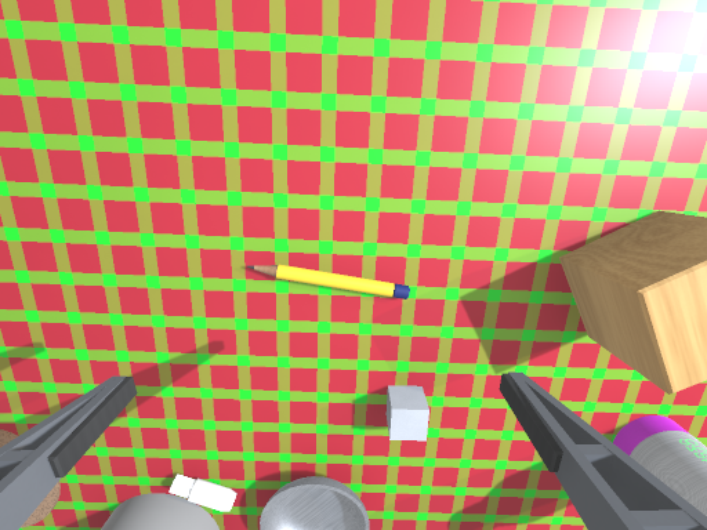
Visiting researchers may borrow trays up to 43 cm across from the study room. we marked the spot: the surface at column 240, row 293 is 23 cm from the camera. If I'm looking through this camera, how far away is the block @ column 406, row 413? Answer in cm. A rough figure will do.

That's 23 cm.

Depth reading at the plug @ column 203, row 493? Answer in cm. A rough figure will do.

The camera is 26 cm from the plug @ column 203, row 493.

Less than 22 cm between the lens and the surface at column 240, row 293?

No.

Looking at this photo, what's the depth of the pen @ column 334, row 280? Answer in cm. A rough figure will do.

The camera is 22 cm from the pen @ column 334, row 280.

